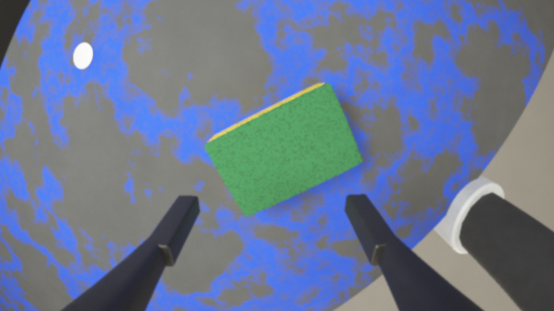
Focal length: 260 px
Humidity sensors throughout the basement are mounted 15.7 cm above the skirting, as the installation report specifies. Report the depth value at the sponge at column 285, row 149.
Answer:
approximately 17.5 cm
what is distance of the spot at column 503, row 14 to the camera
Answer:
approximately 17.6 cm
